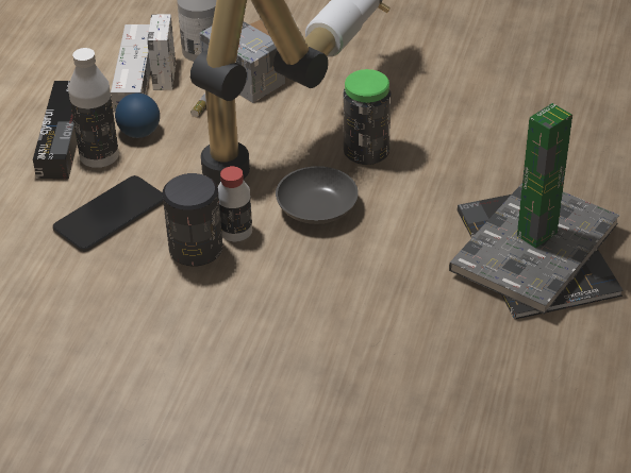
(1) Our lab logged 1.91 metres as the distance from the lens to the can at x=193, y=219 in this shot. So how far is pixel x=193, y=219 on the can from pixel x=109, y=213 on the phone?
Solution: 0.19 metres
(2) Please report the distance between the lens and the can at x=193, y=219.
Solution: 1.91 metres
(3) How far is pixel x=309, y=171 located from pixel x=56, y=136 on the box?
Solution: 0.38 metres
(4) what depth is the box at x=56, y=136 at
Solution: 2.13 metres
